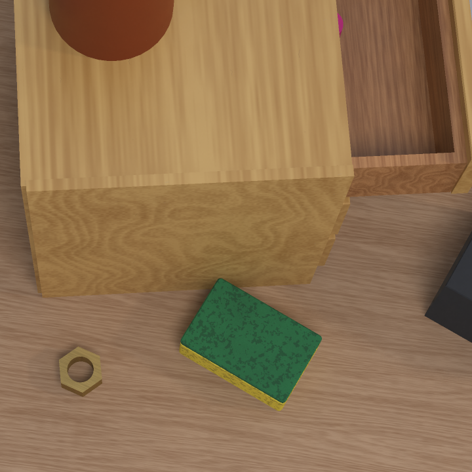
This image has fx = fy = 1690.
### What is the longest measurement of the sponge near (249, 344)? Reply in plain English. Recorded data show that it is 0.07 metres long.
0.07 metres, as you mentioned.

